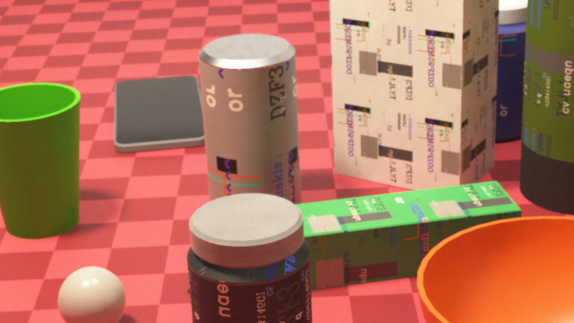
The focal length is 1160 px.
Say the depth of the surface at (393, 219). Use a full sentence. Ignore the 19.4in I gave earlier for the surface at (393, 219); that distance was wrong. The z-distance from the camera to the surface at (393, 219) is 28.5in.
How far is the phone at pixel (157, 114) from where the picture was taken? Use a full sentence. Seen from the camera, the phone at pixel (157, 114) lies at a depth of 39.1in.
